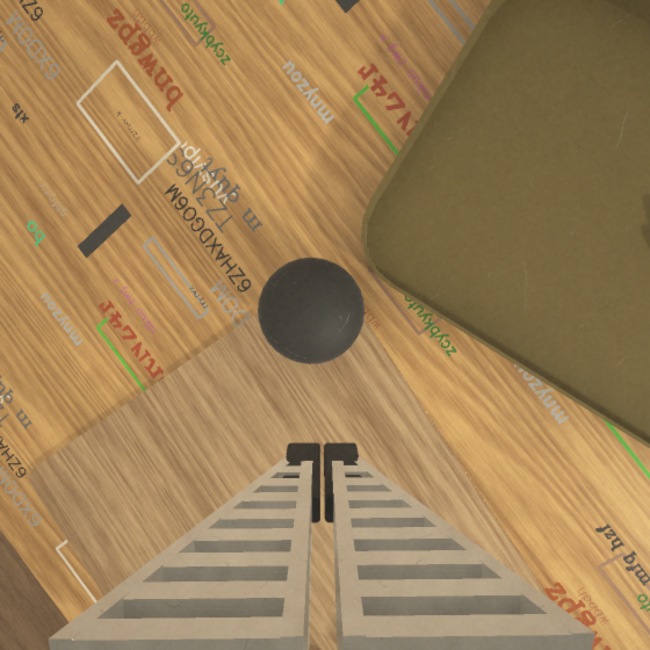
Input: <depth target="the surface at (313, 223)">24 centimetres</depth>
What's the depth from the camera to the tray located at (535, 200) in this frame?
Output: That's 21.7 centimetres.
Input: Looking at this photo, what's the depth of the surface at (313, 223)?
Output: It's 24 centimetres, as stated.
